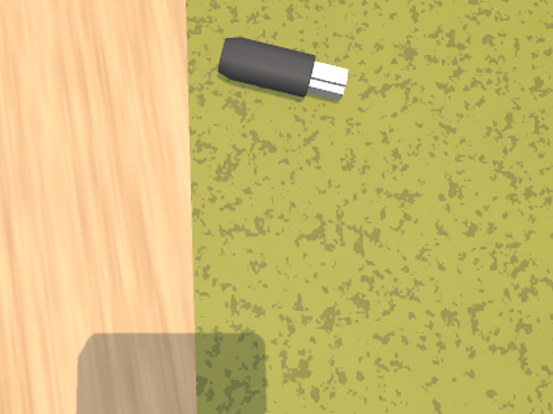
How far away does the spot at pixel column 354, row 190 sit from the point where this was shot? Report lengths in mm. 249mm
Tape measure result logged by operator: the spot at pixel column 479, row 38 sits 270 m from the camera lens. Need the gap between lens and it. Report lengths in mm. I think there's been a mix-up: it looks like 270mm, not 270 m.
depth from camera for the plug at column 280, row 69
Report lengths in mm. 243mm
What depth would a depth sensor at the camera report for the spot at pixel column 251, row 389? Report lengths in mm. 228mm
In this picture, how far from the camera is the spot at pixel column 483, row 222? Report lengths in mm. 252mm
